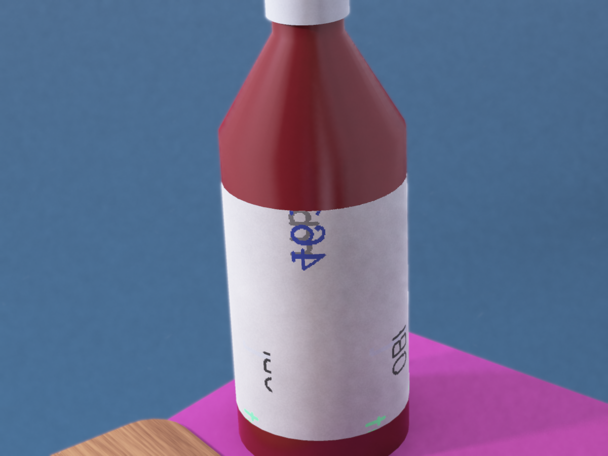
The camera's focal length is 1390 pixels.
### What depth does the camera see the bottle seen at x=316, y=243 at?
0.496 metres

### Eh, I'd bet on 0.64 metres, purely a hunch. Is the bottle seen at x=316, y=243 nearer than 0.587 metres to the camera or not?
yes

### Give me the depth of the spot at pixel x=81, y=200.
2.589 metres

